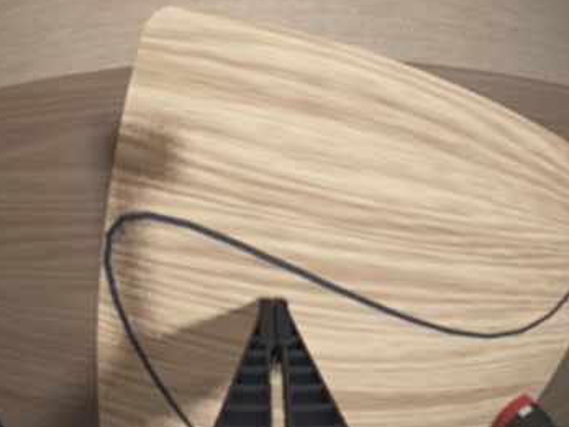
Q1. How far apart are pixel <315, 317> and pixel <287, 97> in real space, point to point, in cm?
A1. 11.7 centimetres

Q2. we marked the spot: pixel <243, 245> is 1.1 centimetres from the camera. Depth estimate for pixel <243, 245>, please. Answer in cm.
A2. Roughly 16.2 centimetres. The 1.1 centimetres figure must have the wrong number or unit.

